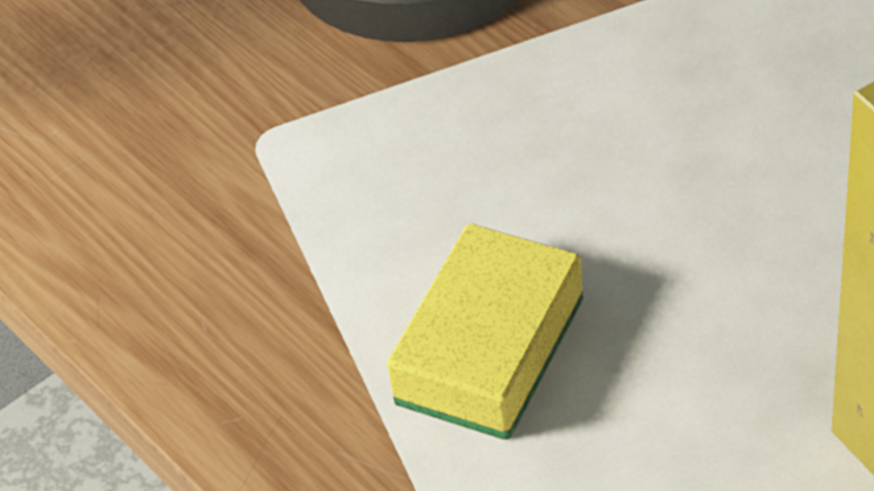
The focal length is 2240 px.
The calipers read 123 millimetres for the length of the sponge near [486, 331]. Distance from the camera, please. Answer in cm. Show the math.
True size = 12.3 cm, as given
Endpoints: (438, 418), (531, 241)
Size in the image = sqrt((531 - 438)**2 + (418 - 241)**2) = 200 px
Depth = focal length * true size / size in the image = 2240 * 12.3 / 200 = 137.8 cm
